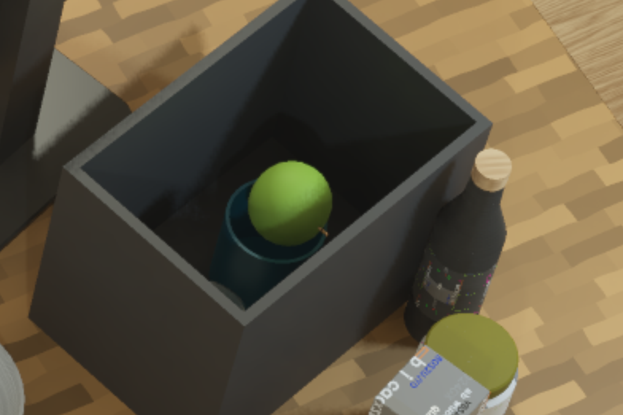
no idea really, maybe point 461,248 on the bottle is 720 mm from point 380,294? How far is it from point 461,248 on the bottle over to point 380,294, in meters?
0.1

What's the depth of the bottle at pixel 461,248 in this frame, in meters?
4.2

